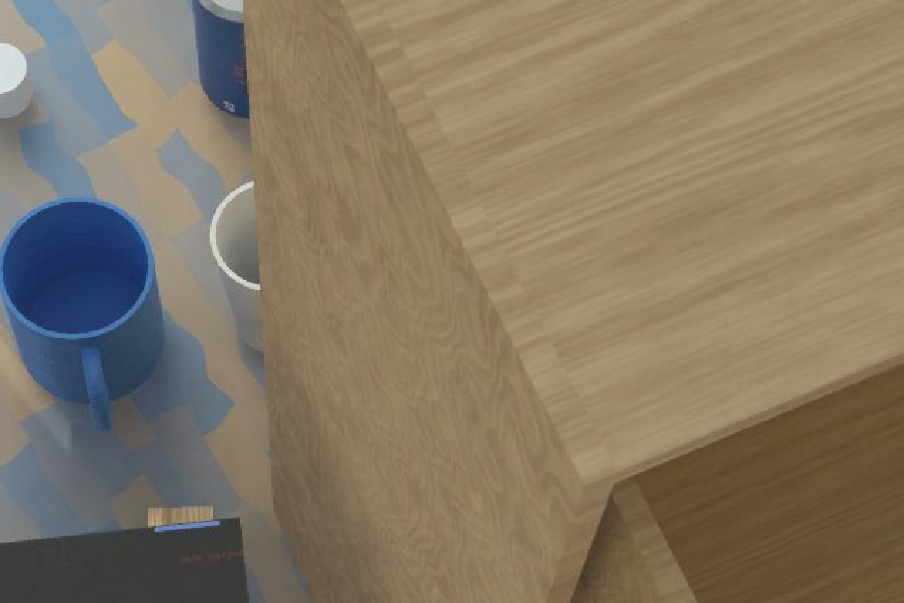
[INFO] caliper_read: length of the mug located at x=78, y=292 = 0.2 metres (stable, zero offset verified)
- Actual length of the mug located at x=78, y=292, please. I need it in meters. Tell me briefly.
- It's 0.2m long.
